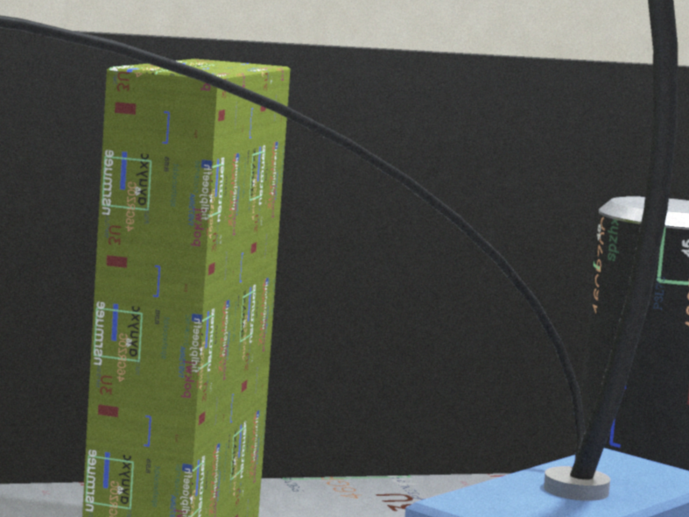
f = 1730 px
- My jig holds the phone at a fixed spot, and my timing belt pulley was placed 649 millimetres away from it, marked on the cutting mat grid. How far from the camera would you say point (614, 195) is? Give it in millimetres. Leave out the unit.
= 1160
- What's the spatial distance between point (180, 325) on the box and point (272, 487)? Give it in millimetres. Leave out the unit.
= 174
